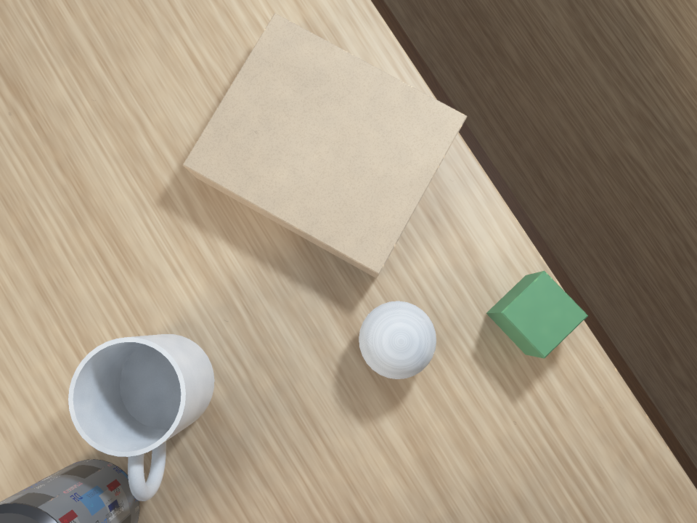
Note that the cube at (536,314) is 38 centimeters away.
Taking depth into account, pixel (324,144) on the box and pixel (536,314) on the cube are 19 centimeters apart.
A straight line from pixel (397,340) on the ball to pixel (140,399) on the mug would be 20 centimeters long.
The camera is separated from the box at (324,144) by 40 centimeters.
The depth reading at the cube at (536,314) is 38 centimeters.
